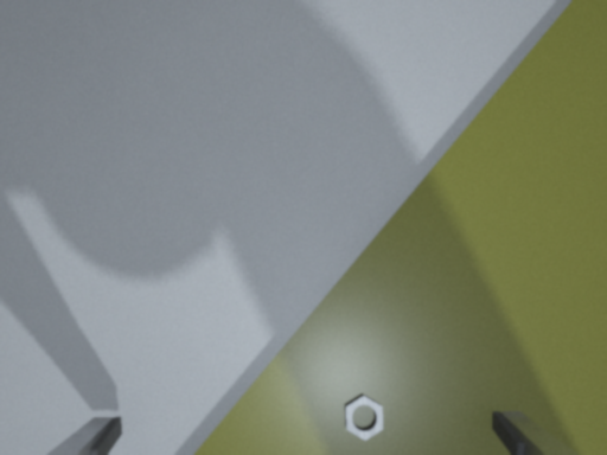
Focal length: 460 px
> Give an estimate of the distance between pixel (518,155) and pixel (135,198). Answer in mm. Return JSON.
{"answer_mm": 118}
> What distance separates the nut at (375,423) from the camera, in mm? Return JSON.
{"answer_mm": 122}
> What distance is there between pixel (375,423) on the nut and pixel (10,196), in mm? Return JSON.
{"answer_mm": 127}
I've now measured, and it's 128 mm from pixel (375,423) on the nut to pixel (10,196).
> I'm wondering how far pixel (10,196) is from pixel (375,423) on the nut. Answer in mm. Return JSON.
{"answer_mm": 128}
